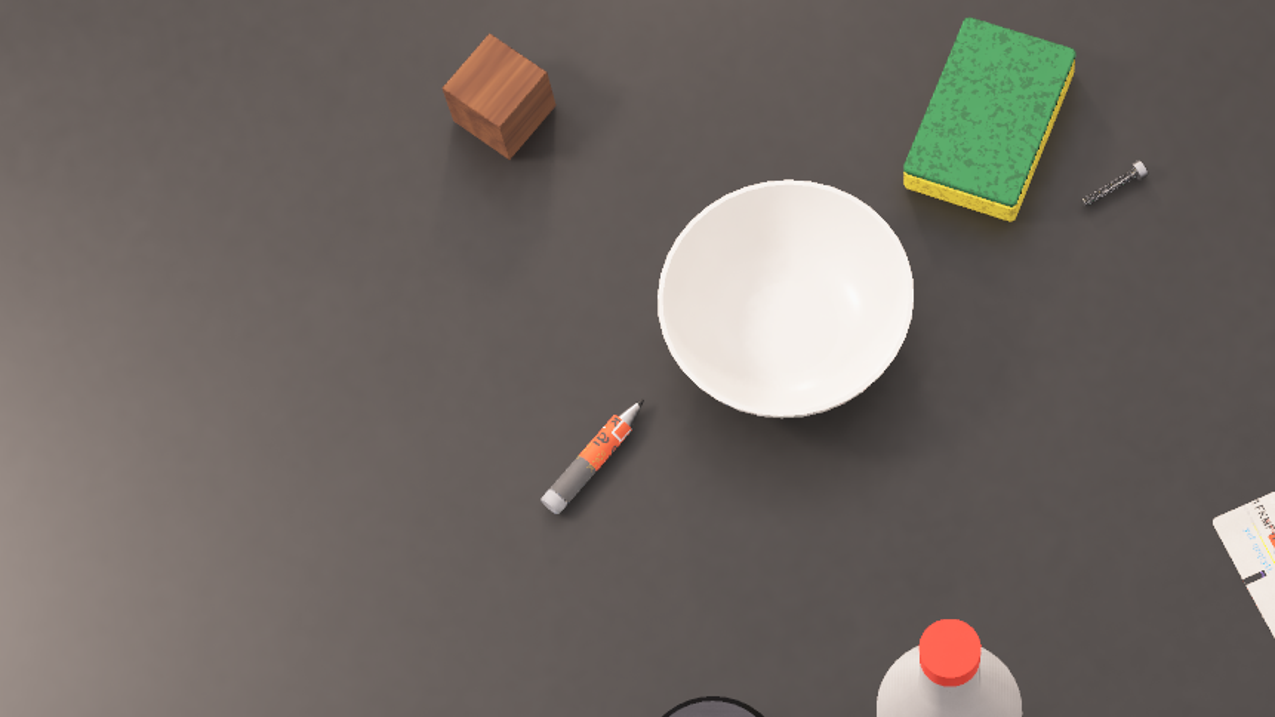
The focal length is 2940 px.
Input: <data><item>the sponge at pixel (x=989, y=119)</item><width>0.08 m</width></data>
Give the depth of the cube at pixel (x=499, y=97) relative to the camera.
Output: about 1.96 m
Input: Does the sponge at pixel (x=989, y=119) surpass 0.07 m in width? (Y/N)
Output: Y
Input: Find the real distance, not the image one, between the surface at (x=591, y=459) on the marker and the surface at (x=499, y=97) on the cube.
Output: about 0.26 m
